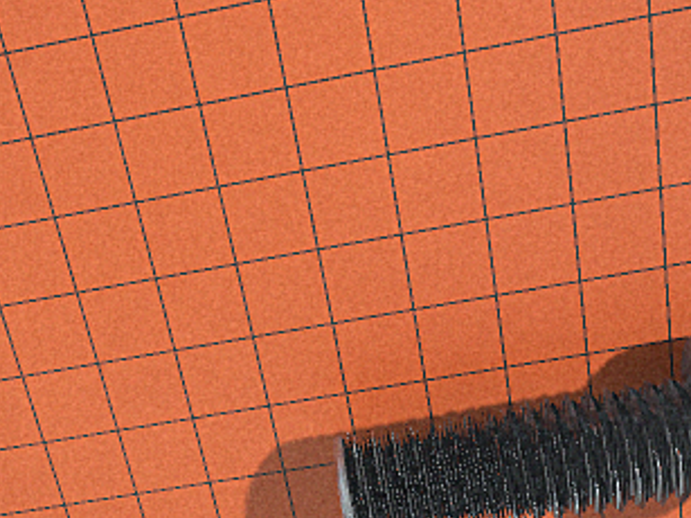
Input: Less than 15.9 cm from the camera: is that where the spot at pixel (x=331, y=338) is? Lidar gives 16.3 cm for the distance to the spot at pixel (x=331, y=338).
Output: nope
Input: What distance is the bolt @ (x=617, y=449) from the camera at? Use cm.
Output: 15.1 cm
